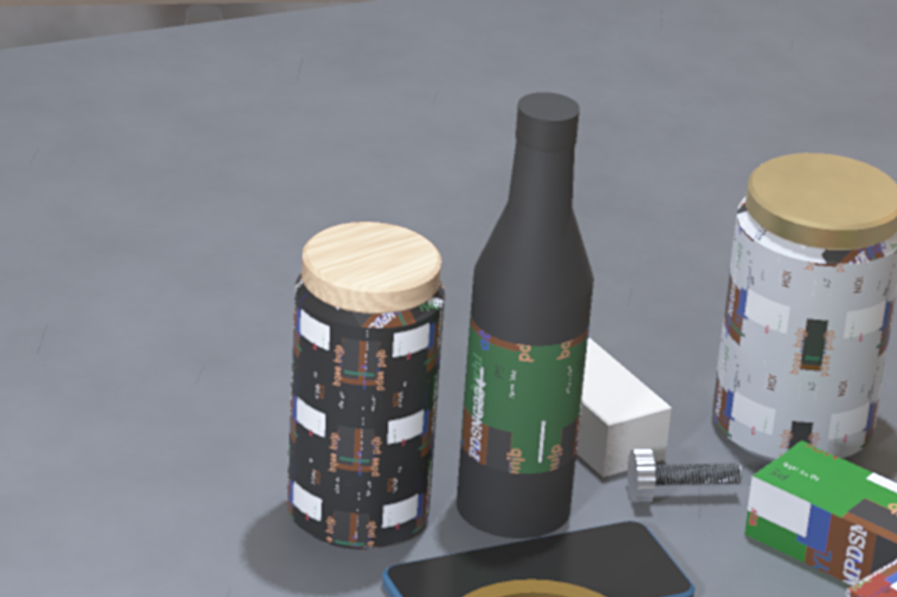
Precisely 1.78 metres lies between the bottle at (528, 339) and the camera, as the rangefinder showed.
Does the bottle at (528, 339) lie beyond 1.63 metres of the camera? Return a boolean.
true

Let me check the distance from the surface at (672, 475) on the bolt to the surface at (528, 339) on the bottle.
approximately 0.16 metres

